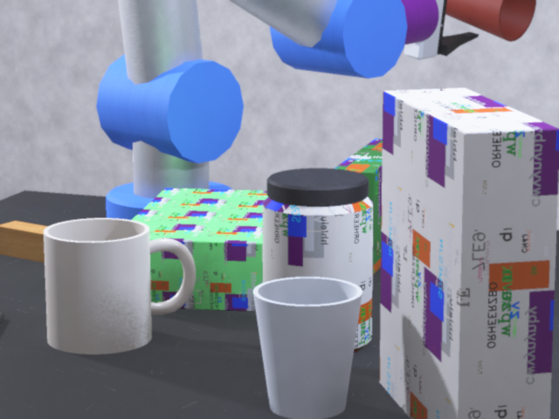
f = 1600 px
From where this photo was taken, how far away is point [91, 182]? Around 4.47 m
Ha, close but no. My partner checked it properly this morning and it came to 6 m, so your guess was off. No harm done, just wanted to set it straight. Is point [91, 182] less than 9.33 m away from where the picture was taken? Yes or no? Yes
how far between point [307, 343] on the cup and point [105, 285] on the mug Around 0.288 m
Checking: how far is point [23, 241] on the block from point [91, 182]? Around 4.008 m
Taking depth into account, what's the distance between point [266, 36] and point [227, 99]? Around 3.406 m
